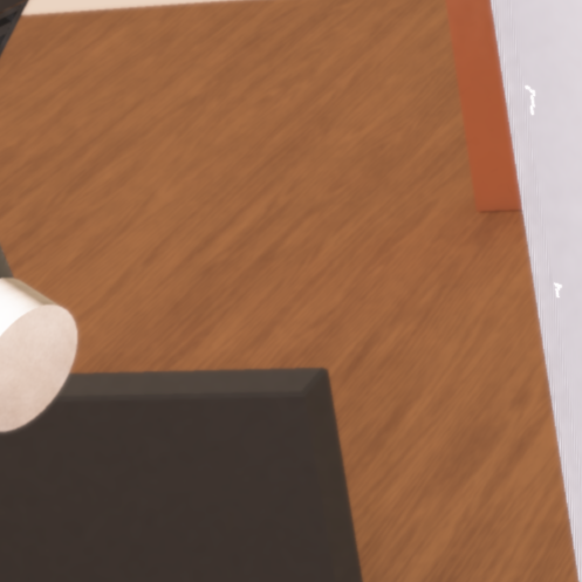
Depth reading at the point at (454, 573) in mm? 3084mm, roughly.
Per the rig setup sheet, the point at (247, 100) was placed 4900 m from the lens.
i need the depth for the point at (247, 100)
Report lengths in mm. 4900 m can't be right. It looks like about 4889mm.
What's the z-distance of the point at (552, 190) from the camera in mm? The depth is 267mm.
